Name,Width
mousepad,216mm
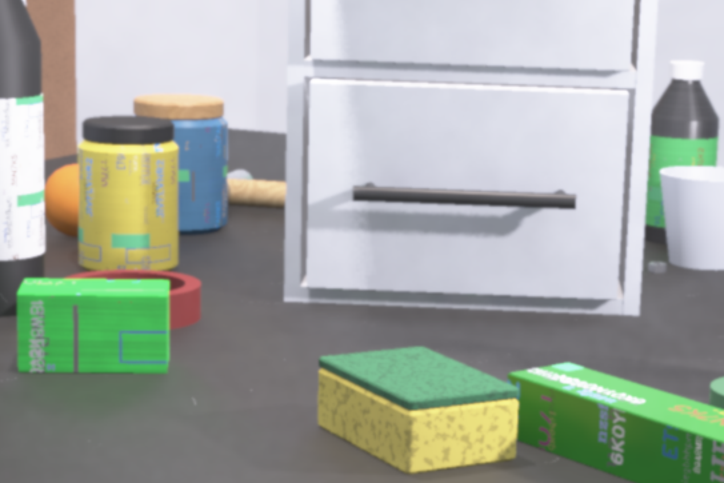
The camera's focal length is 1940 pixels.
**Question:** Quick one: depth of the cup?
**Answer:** About 1586mm.

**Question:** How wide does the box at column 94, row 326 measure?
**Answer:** About 58mm.

